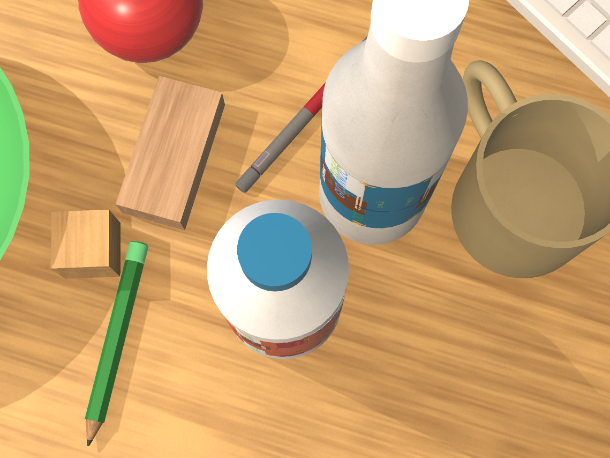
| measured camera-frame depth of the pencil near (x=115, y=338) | 49 cm |
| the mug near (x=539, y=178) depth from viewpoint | 51 cm |
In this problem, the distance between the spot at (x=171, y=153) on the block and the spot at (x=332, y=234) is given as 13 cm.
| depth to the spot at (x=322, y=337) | 45 cm |
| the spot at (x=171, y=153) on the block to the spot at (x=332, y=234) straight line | 13 cm |
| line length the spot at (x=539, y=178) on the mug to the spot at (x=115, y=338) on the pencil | 24 cm |
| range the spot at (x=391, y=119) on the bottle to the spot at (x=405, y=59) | 5 cm |
